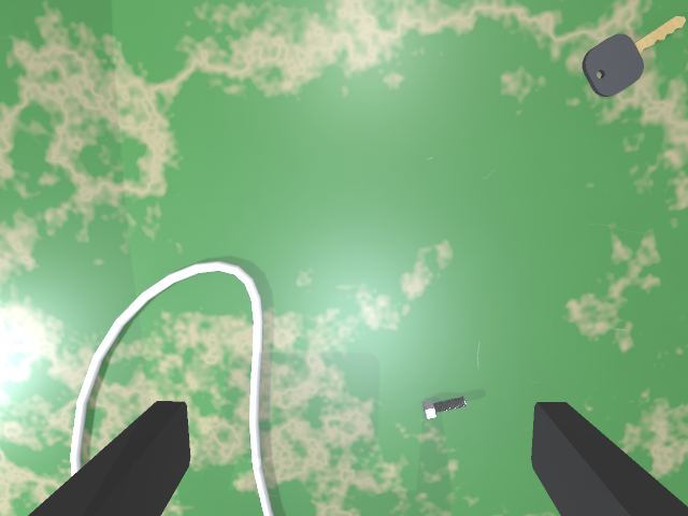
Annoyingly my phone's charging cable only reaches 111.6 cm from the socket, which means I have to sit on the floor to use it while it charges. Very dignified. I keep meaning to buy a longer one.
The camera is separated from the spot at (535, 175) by 23.7 cm.
